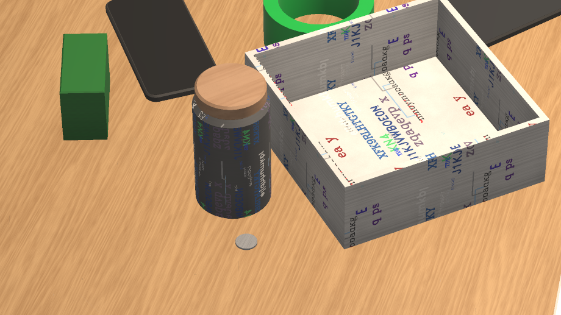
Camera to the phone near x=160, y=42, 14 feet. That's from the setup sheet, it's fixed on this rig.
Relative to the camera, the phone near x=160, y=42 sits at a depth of 14 feet.
